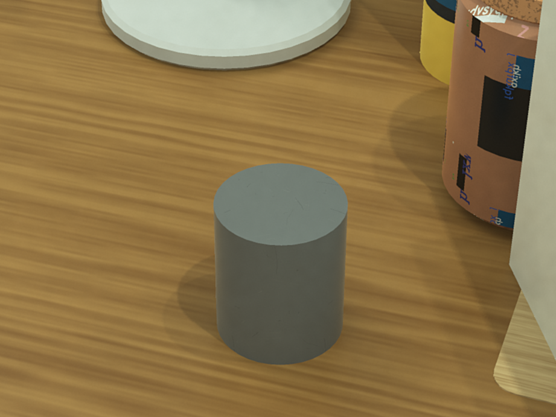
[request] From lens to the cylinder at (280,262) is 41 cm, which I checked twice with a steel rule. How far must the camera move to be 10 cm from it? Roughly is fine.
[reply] 31 cm
